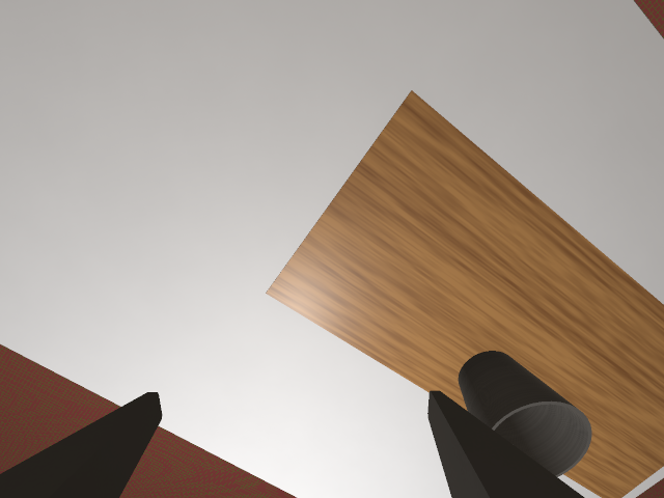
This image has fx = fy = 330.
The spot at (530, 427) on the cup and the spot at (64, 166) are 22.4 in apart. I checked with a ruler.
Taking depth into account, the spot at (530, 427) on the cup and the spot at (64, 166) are 22.4 in apart.
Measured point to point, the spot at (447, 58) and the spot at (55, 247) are 17.2 in apart.
